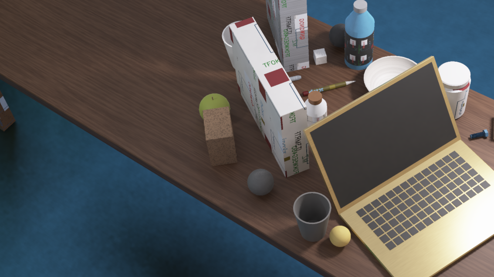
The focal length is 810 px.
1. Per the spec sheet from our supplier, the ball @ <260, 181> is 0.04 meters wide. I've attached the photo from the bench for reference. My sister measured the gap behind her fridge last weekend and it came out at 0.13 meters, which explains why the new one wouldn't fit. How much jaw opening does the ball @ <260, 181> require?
0.04 meters
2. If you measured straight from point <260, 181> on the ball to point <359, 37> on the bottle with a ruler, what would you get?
I get 0.3 meters.
